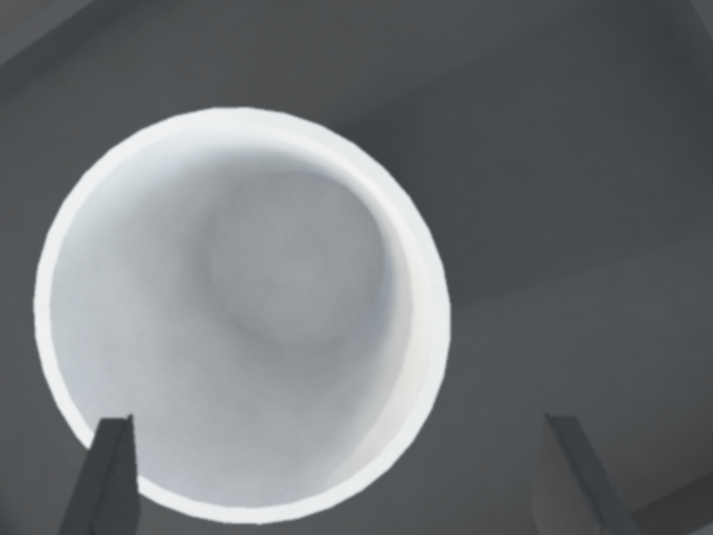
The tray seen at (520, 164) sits 9.7 inches from the camera.
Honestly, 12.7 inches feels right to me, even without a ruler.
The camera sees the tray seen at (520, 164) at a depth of 9.7 inches.
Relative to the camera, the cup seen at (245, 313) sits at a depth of 10 inches.
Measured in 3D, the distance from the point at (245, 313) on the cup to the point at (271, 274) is 0.6 inches.
